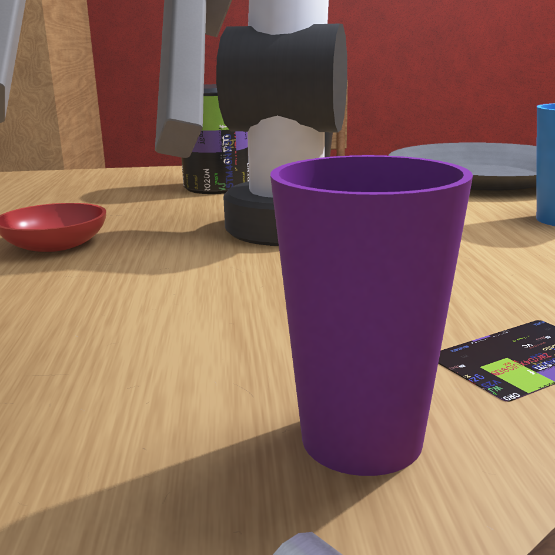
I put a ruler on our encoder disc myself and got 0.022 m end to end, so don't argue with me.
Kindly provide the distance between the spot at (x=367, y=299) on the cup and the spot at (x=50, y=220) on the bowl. 0.423 m
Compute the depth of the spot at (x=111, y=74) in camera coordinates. 2.598 m
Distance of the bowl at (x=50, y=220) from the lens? 0.567 m
